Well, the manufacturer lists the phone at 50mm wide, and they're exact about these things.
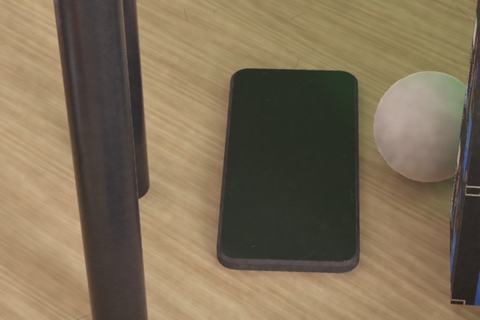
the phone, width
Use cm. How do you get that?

True span = 5.0 cm (as stated)
Answer: 5.0 cm
